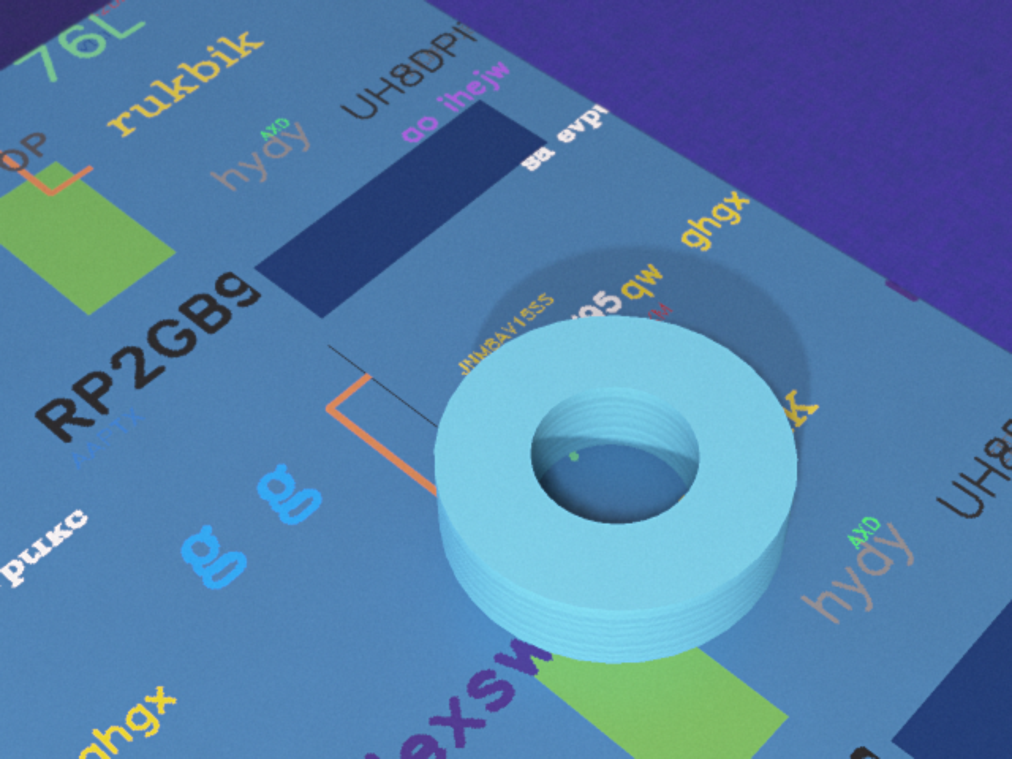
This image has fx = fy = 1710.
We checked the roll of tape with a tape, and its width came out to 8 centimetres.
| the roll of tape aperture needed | 8 centimetres. |
